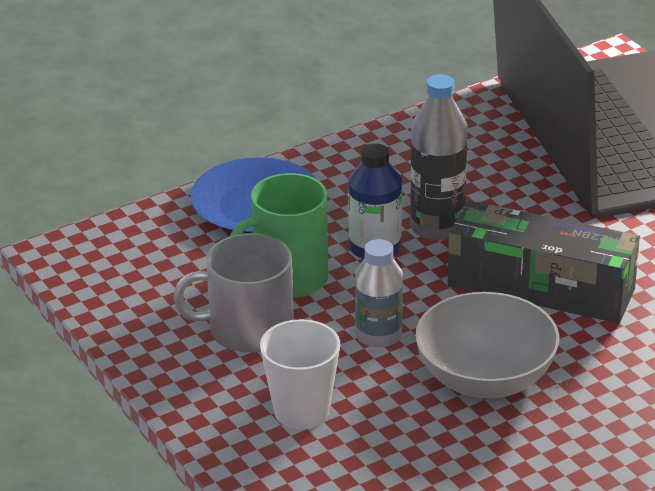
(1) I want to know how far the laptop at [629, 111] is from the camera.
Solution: ~2.61 metres
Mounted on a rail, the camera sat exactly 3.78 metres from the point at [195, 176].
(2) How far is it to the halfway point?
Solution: 1.89 metres
